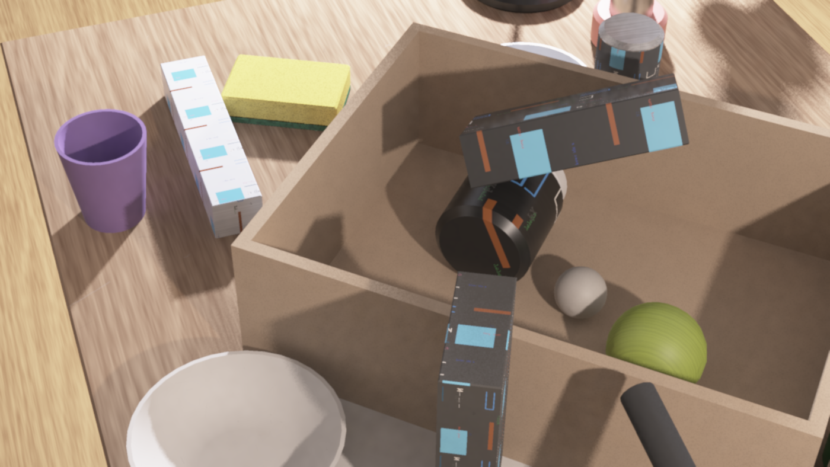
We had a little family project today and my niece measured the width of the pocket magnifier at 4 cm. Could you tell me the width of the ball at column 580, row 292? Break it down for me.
Distance from the camera ≈ 100.6 cm
Edges: (554, 292), (606, 292)
Size in the image = 606 − 554 = 52 px
Focal length ≈ 1340 px
True size = distance from the camera × size in the image / focal length = 100.6 × 52 / 1340 = 3.9 cm
